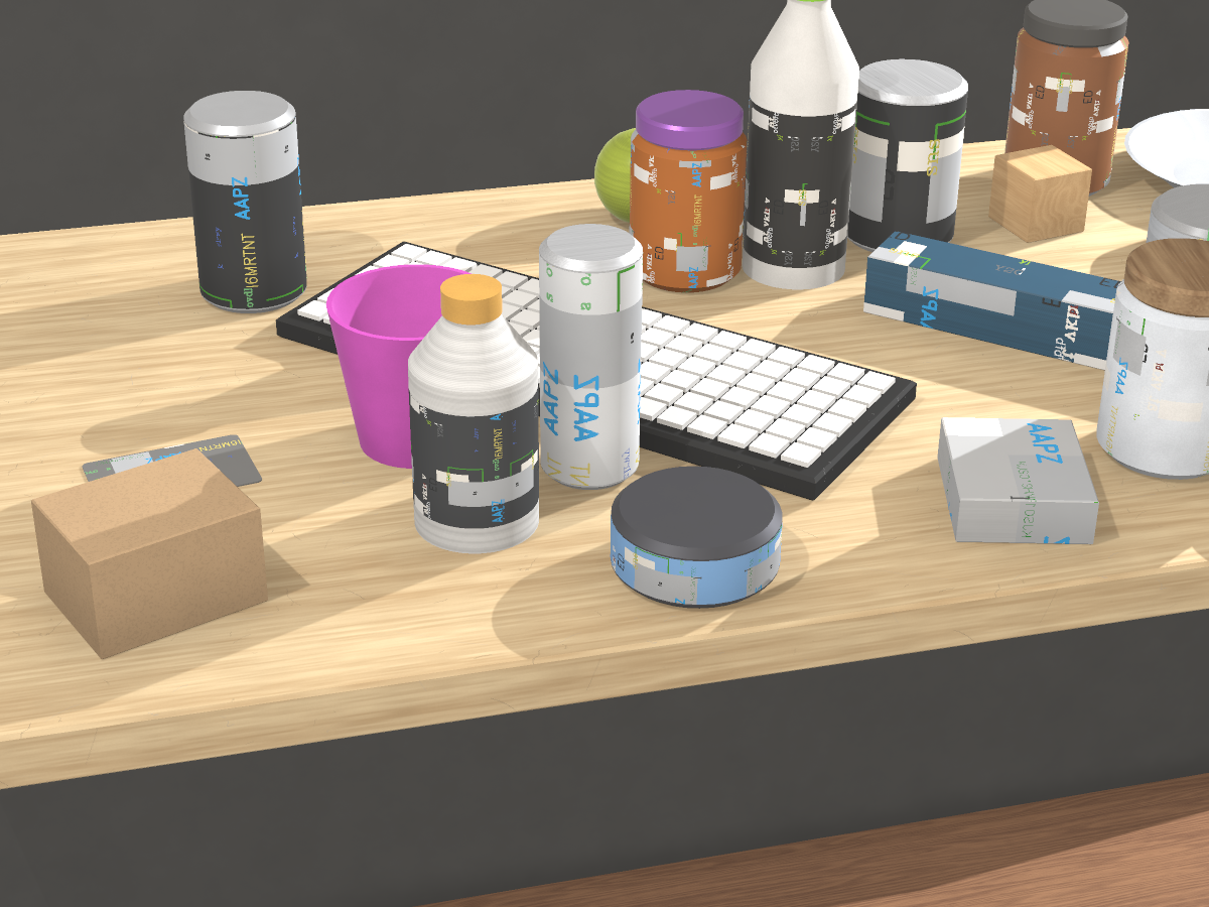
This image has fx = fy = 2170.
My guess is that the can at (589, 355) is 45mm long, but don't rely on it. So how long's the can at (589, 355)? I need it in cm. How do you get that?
Distance ≈ 113.0 cm
Endpoints: (590, 224), (590, 489)
Apparent span = 489 - 224 = 265 px
Actual span = distance * apparent span / focal length = 113.0 * 265 / 2170 = 13.8 cm
